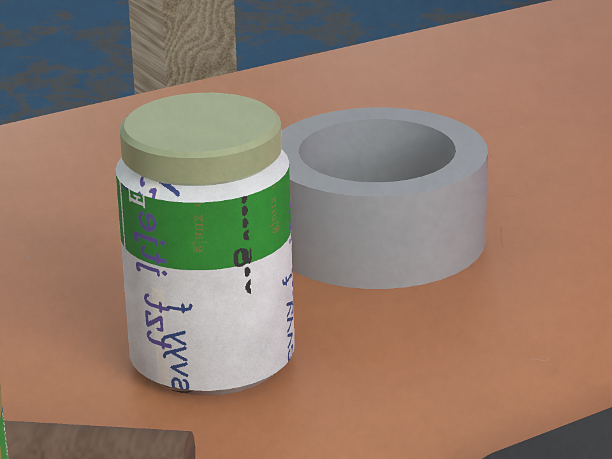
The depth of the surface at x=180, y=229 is 72.6 centimetres.
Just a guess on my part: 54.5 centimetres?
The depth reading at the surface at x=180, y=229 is 72.6 centimetres.
